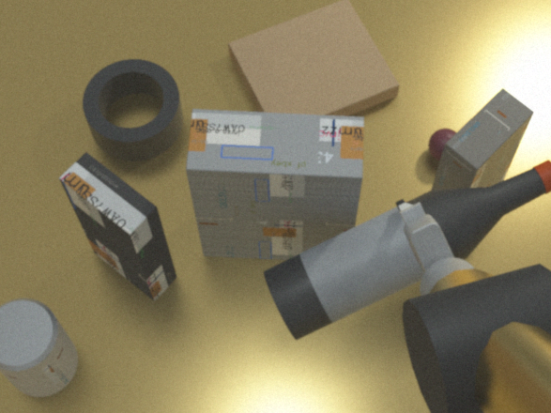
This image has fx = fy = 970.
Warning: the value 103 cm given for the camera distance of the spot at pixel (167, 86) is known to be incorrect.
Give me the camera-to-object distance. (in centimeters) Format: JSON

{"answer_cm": 114}

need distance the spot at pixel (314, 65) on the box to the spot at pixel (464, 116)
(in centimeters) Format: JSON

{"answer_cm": 19}

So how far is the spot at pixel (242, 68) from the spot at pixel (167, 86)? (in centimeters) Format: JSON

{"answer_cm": 10}

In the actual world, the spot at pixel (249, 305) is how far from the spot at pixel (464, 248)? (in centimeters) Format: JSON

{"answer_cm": 27}

